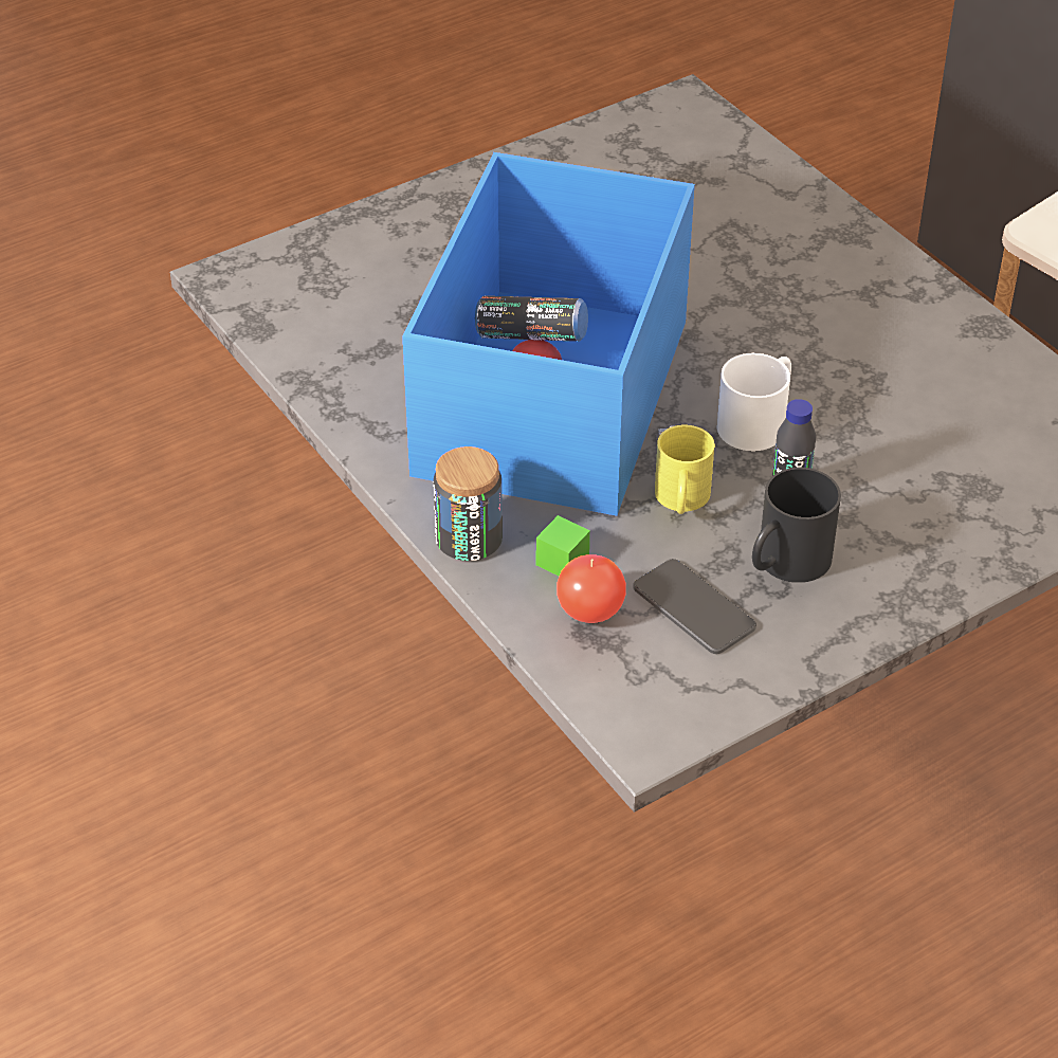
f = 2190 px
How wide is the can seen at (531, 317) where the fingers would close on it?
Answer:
around 0.05 meters
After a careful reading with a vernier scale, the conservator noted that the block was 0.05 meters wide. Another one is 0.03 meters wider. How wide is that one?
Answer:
0.08 meters
